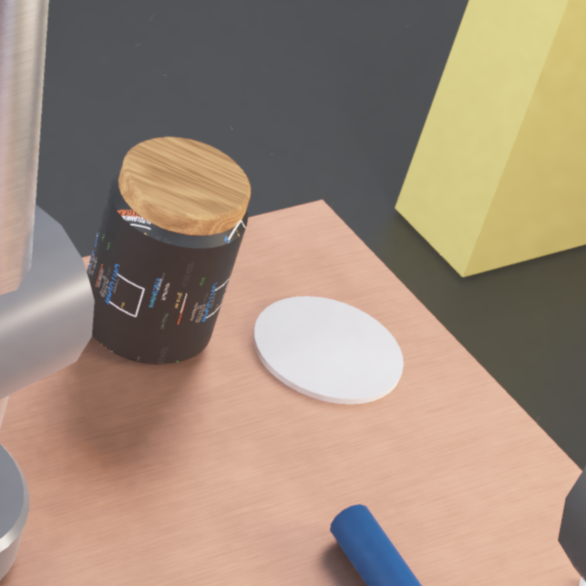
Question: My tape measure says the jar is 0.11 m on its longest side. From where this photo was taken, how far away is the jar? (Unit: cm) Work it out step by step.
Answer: Physical span = 11.0 cm (your figure)
Edge pixels: (134, 360), (196, 142)
Span in the image = √((196 − 134)² + (360 − 142)²) = 227 px
Focal length ≈ 2950 px
Distance from the camera = focal length × physical span / span in the image = 2950 × 11.0 / 227 = 143.0 cm
